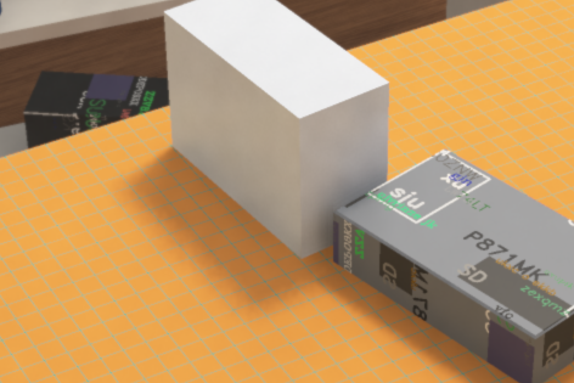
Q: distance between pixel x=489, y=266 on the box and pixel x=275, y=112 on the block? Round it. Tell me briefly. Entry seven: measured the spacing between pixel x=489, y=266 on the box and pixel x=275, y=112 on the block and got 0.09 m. 0.09 m, going by the figure you gave.
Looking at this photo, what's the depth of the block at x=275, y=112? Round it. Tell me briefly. 0.64 m from the camera.
